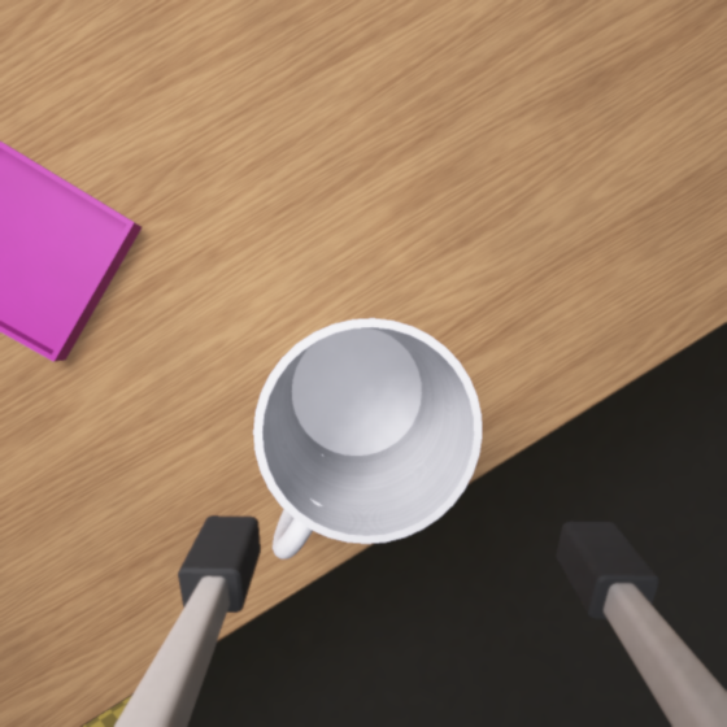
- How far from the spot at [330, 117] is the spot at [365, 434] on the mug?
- Looks like 197 mm.
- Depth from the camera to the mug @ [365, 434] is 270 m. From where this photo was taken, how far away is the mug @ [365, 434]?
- 270 m can't be right. It looks like about 270 mm.
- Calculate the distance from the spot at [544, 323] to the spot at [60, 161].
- Just about 313 mm.
